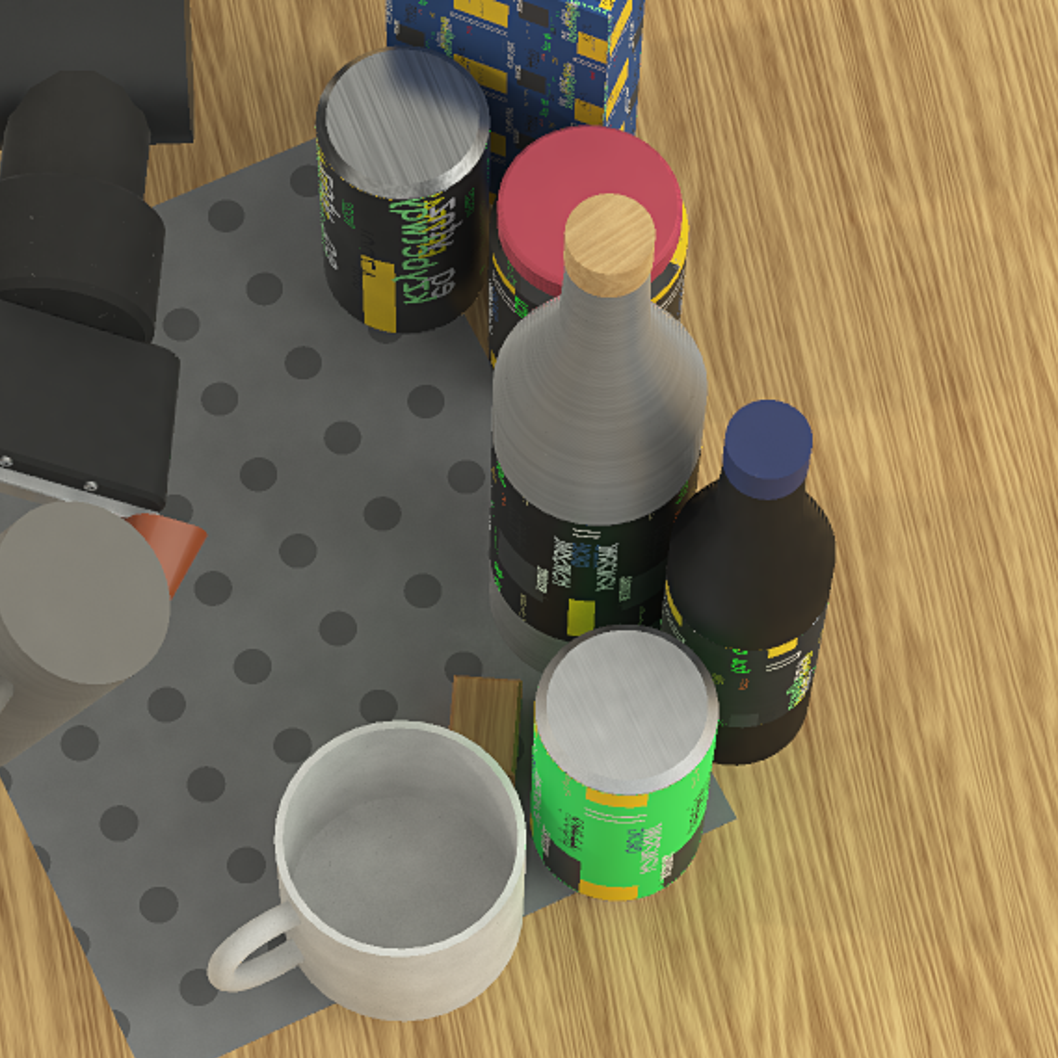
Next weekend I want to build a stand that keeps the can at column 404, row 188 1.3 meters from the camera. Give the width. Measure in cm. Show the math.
Depth ≈ 176.5 cm
Endpoints: (320, 189), (488, 189)
Size in the image = 488 - 320 = 168 px
Focal length ≈ 4650 px
Real size = depth × size in the image / focal length = 176.5 × 168 / 4650 = 6.4 cm
